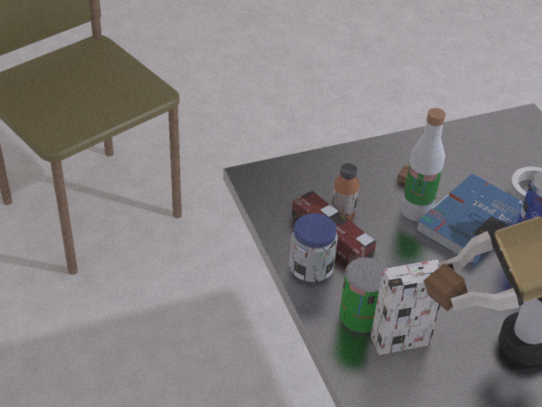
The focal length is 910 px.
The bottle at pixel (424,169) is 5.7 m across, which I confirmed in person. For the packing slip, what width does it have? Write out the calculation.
5.7 m can't be right, so I'll go by the picture.
Distance from the camera ≈ 163.0 cm
Edges: (410, 161), (442, 167)
Size in pixels = sqrt((442 - 410)^2 + (167 - 161)^2) = 33 px
Actual size = distance from the camera * size in pixels / focal length = 163.0 * 33 / 910 = 5.9 cm
